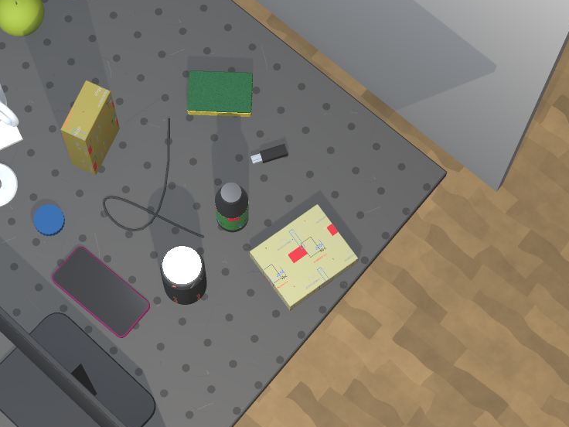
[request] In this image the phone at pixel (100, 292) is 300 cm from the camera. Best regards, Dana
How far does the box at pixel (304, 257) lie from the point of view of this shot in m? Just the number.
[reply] 2.99
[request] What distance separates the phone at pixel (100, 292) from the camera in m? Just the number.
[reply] 3
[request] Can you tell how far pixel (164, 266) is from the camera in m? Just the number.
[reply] 2.88
